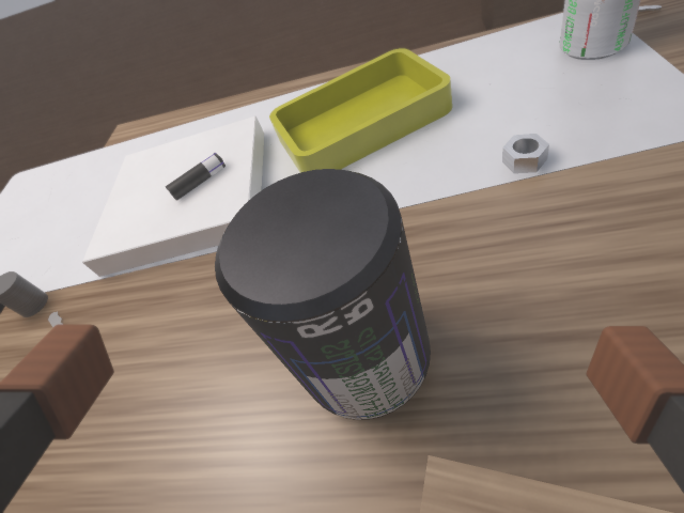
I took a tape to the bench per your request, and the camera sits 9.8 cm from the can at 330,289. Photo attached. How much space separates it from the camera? The depth is 9.8 cm.
